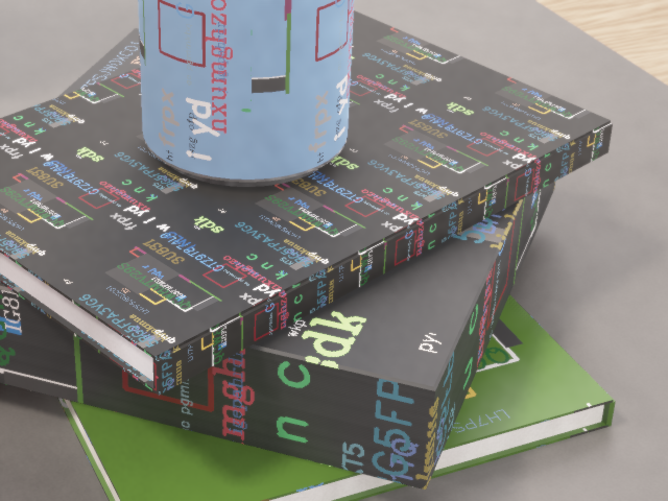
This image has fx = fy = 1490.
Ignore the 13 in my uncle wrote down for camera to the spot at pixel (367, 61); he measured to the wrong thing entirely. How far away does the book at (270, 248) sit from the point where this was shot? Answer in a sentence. In camera coordinates, the book at (270, 248) has a depth of 16.9 in.
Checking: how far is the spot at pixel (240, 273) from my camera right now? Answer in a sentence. In camera coordinates, the spot at pixel (240, 273) has a depth of 16.5 in.
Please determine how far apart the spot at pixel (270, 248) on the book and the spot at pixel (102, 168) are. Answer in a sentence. The direct distance between the spot at pixel (270, 248) on the book and the spot at pixel (102, 168) works out to 2.7 in.
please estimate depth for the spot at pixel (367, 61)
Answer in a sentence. The spot at pixel (367, 61) has a depth from the camera of 21.2 in.
